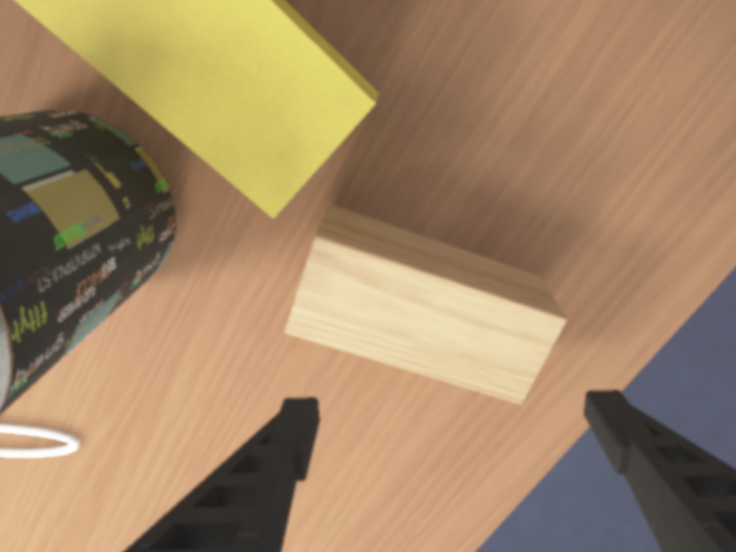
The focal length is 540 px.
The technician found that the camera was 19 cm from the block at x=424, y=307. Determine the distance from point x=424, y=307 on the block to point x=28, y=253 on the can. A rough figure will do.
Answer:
around 12 cm
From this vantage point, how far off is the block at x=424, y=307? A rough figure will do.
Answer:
19 cm
